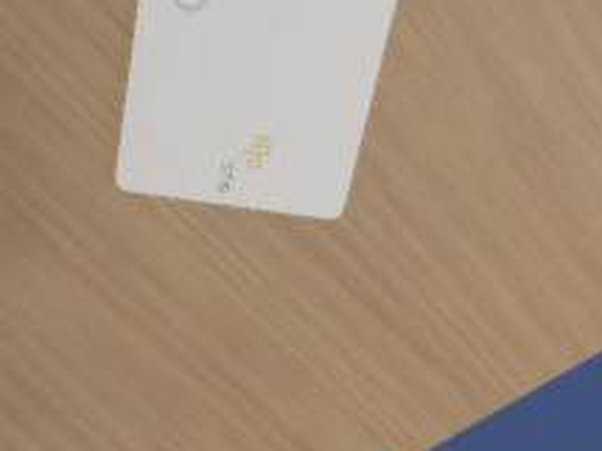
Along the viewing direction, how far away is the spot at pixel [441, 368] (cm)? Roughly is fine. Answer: approximately 30 centimeters
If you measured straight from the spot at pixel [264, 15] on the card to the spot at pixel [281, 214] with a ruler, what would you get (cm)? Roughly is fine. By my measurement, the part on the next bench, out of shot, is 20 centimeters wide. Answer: approximately 5 centimeters
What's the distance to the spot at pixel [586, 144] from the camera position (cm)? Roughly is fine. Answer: approximately 27 centimeters
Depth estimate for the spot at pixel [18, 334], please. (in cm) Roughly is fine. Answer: approximately 29 centimeters
